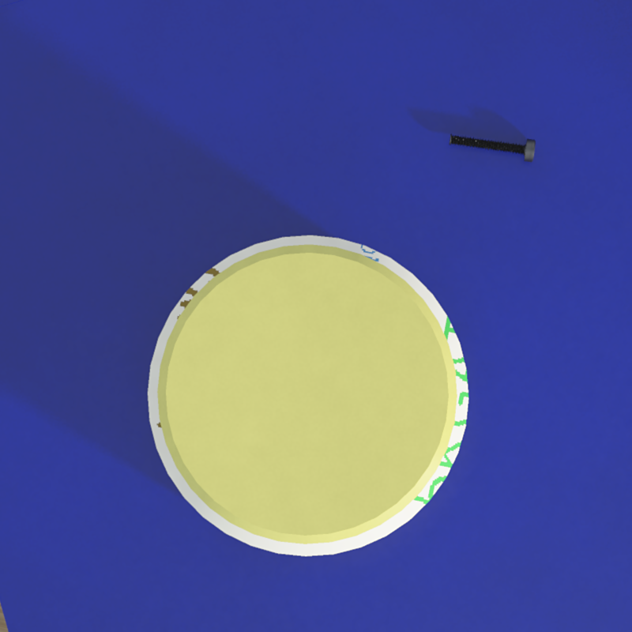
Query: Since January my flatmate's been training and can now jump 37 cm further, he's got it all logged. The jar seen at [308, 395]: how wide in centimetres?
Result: Roughly 7.3 cm
